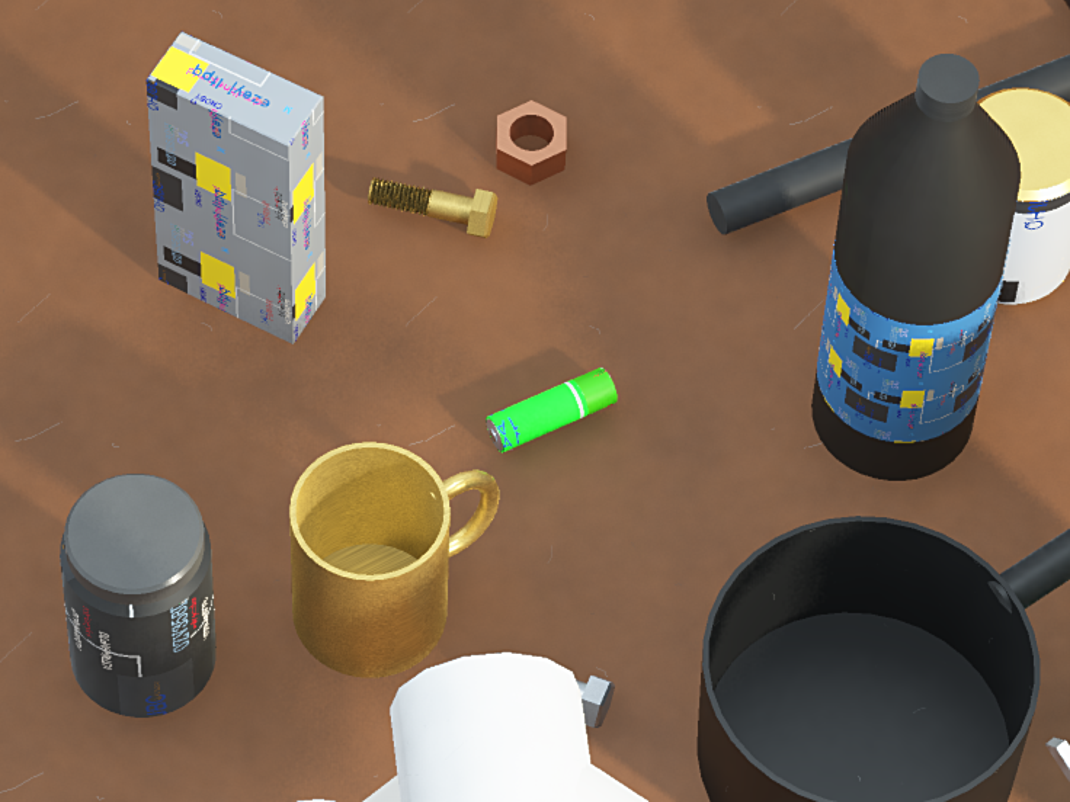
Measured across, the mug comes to 0.09 meters.
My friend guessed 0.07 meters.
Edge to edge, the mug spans 0.09 meters.
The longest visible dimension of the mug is 0.12 meters.
